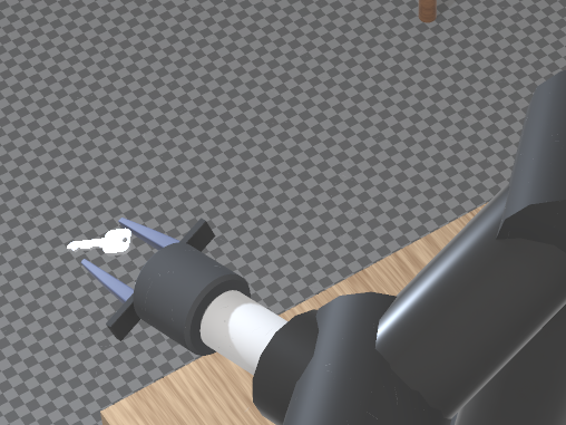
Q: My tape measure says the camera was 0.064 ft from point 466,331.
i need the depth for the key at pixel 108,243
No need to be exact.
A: Depth: 5 ft.
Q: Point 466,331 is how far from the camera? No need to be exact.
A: It looks closer to 5 ft, so I'd double-check that 0.064 ft.
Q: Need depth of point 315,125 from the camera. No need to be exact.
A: It's 11 ft away.
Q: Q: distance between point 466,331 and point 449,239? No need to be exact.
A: Close to 2 ft.
